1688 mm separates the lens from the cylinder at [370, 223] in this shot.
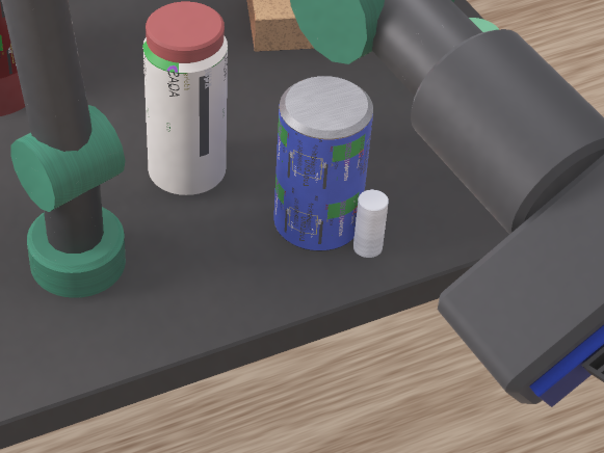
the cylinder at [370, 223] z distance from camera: 1688 mm
